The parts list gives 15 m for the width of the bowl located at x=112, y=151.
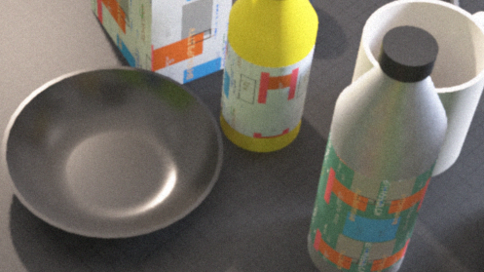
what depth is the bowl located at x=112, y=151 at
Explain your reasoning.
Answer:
15 m can't be right, so I'll go by the picture.
Real span ≈ 14.9 cm
Edges: (2, 151), (222, 151)
Apparent span = 222 - 2 = 220 px
Focal length ≈ 1100 px
Depth = focal length · real span / apparent span = 1100 · 14.9 / 220 = 74.5 cm
